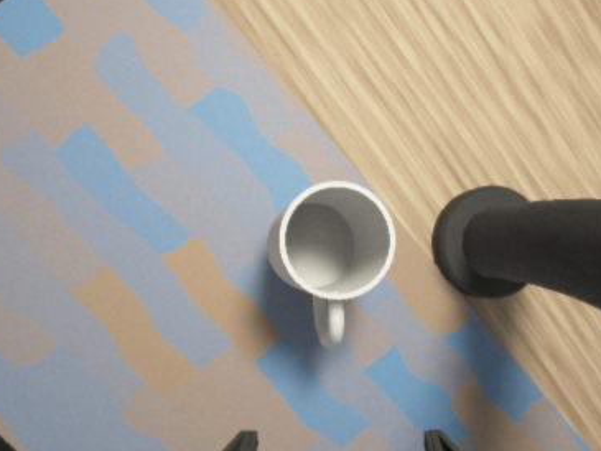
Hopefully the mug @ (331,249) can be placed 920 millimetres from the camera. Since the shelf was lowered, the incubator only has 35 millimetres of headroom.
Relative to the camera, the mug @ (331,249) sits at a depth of 451 millimetres.
